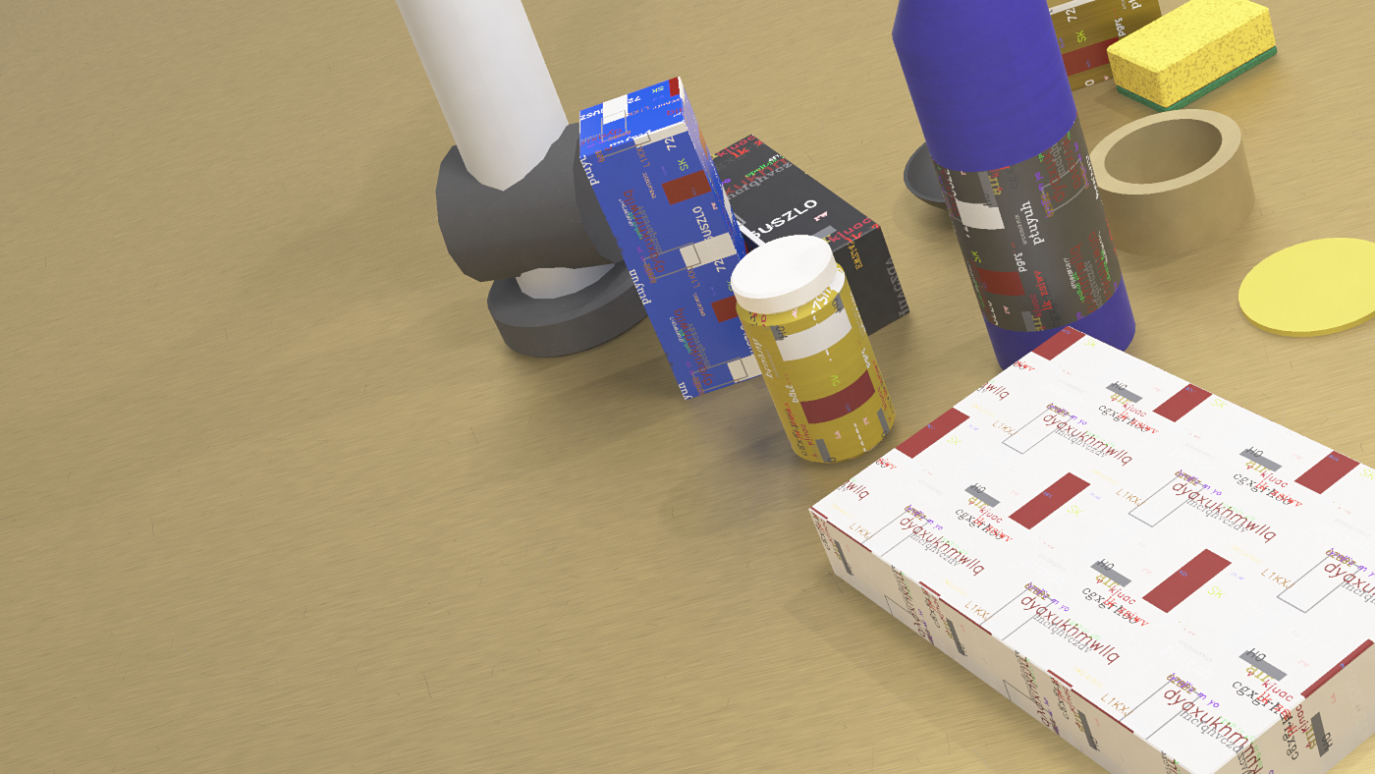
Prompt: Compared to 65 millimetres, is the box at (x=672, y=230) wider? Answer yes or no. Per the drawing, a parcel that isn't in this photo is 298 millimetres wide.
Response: yes

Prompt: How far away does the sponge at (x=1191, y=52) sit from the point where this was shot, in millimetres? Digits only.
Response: 1411

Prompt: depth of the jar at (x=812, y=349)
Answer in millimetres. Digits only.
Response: 1179

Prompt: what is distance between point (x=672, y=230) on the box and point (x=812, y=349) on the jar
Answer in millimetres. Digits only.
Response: 149

